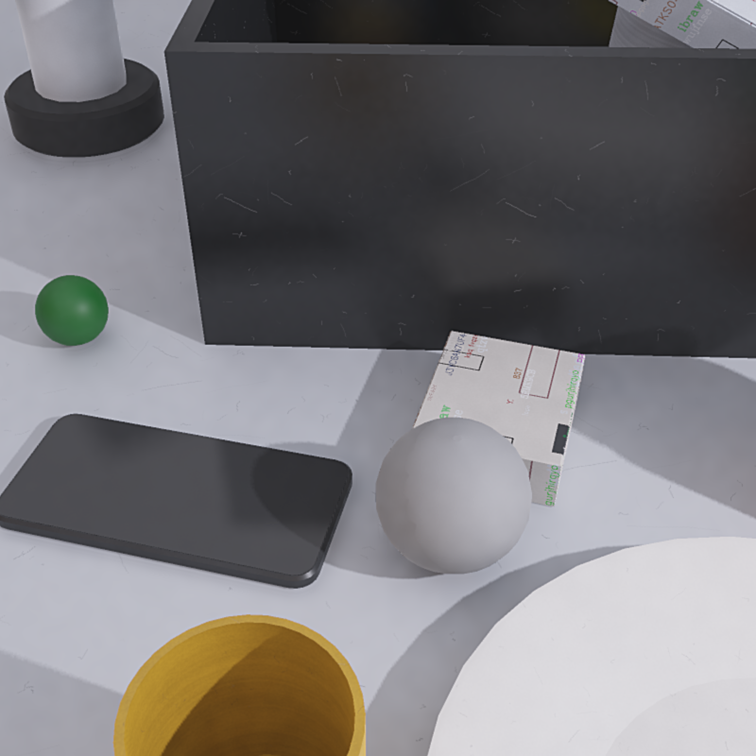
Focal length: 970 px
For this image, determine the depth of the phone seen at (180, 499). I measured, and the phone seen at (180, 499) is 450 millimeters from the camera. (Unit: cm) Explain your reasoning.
Depth ≈ 45.0 cm, as given
So the depth is 45.0 cm.
